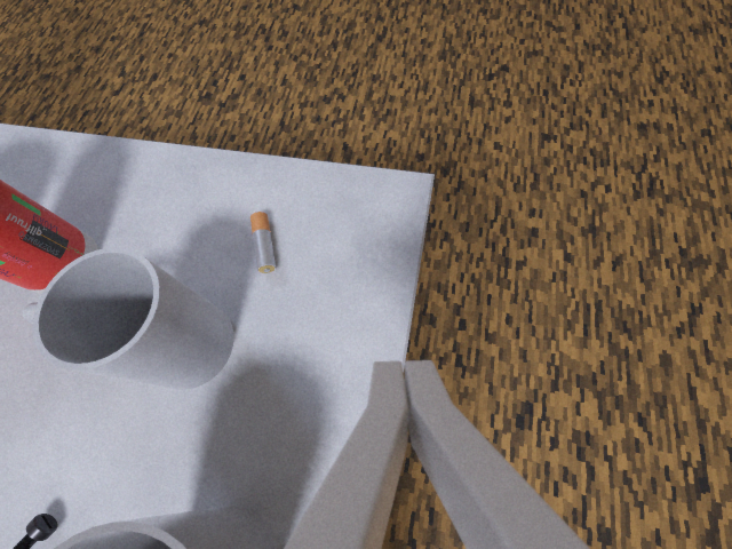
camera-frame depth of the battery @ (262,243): 11.5 in
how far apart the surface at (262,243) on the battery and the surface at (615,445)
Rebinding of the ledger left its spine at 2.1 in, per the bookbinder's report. 35.3 in
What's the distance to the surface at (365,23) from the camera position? 54.6 in
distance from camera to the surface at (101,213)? 13 in
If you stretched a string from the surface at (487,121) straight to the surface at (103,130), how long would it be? 50.6 in
